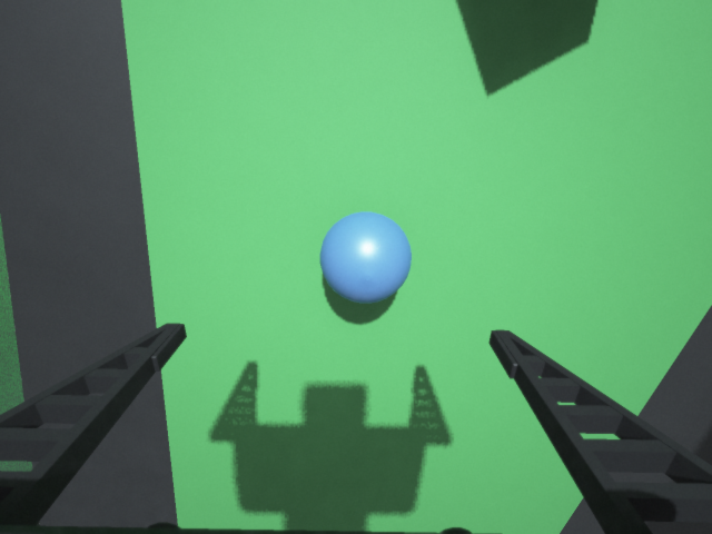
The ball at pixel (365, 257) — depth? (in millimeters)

140

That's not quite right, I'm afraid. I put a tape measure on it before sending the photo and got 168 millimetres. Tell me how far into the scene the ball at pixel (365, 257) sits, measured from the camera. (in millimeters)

168

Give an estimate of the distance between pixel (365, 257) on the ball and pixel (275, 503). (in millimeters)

292

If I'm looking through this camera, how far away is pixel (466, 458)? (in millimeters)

304

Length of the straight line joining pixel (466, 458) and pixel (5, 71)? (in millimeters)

413

